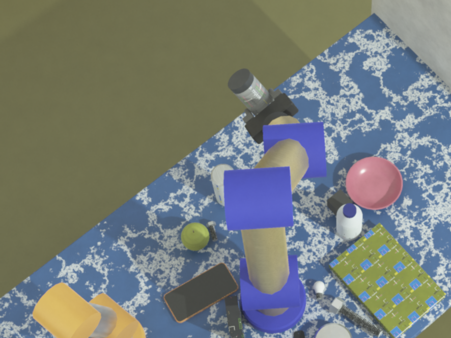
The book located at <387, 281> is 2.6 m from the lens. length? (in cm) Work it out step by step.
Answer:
Depth = 260.0 cm (as stated)
Edges: (354, 244), (420, 318)
Size in the image = √((420 − 354)² + (318 − 244)²) = 99 px
Focal length ≈ 1170 px
Actual size = depth × size in the image ÷ focal length = 260.0 × 99 ÷ 1170 = 22.0 cm
